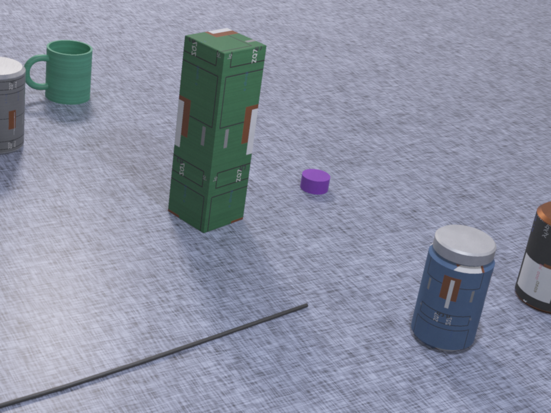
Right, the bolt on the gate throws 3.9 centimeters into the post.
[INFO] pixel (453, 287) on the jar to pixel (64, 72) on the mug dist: 71.6 centimeters
